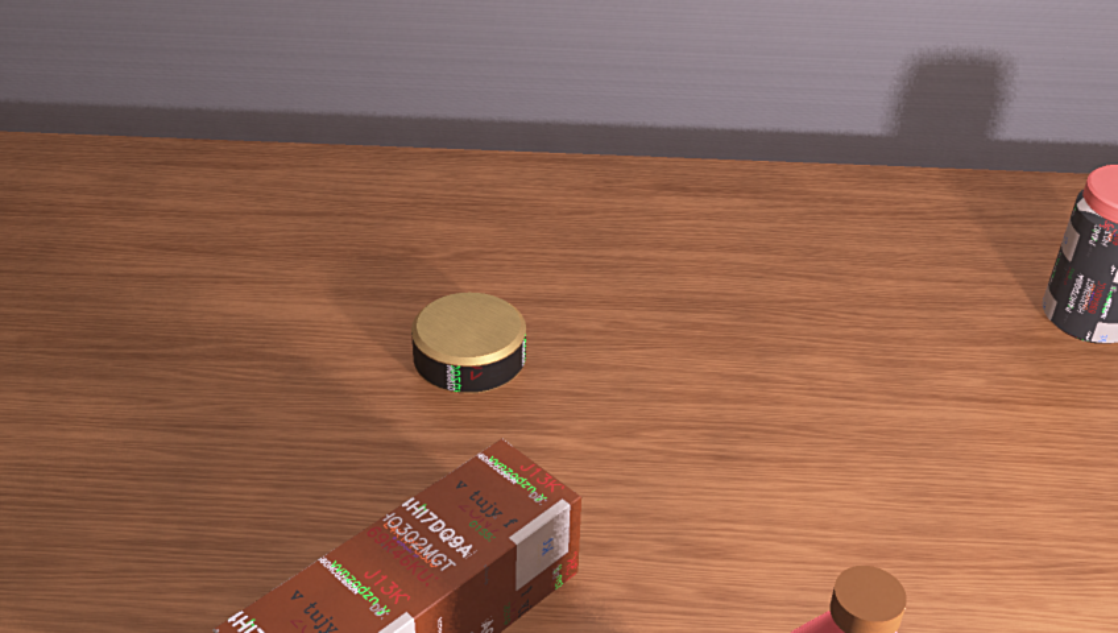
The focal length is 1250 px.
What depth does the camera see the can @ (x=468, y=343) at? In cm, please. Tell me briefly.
Depth: 91.1 cm.
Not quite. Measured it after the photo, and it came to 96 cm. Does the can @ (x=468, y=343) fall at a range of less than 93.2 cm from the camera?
no
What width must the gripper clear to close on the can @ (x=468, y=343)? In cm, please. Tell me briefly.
8.6 cm wide.
